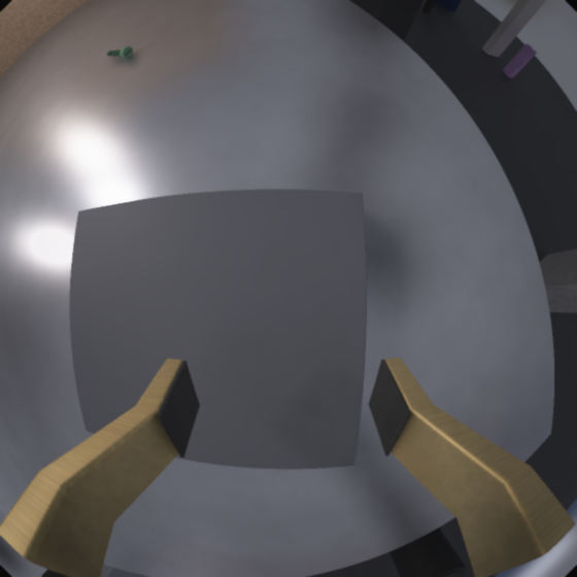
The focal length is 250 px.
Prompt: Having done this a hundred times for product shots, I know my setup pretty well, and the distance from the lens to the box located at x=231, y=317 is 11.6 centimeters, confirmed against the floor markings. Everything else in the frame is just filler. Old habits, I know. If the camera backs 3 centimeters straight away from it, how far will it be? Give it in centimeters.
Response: 14.6 centimeters.

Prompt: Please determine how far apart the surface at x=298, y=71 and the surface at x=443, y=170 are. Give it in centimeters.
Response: 14.1 centimeters.

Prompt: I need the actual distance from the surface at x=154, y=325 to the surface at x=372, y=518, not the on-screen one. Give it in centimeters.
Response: 22.2 centimeters.

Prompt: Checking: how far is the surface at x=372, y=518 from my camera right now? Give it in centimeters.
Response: 13.4 centimeters.

